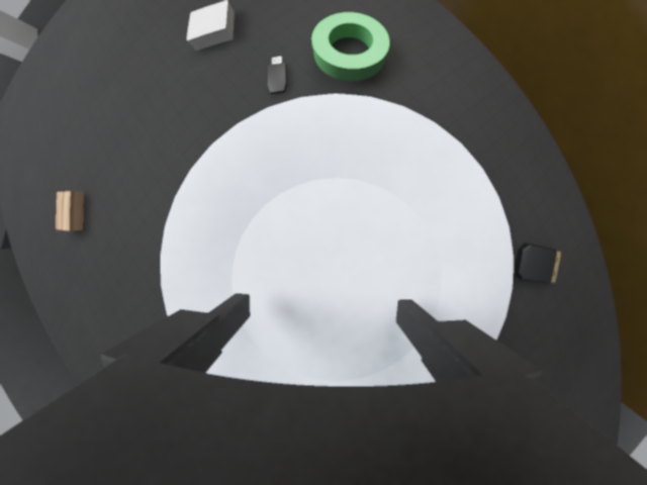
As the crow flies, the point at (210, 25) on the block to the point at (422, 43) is 17cm.
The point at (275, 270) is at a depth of 18cm.
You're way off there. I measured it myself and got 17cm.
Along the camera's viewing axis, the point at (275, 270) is 17cm out.
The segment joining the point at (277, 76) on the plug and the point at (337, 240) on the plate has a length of 12cm.
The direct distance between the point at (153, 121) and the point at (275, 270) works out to 15cm.
